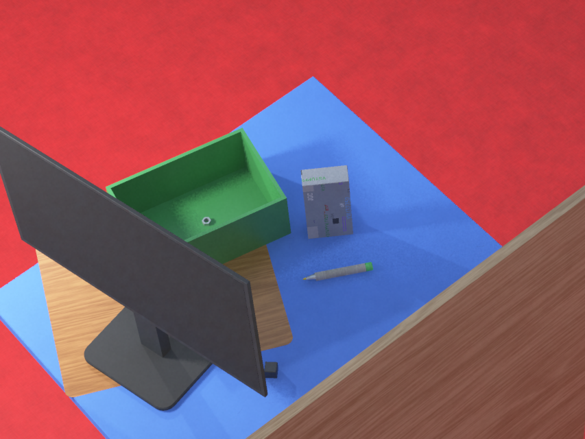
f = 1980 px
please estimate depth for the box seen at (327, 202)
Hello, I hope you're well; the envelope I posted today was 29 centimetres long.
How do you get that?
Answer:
Physical size ≈ 8.8 cm
Opposite edges: (305, 204), (350, 199)
Apparent size = √((350 − 305)² + (204 − 199)²) = 45 px
Distance from the camera = focal length × physical size ÷ apparent size = 1980 × 8.8 ÷ 45 = 387.2 cm
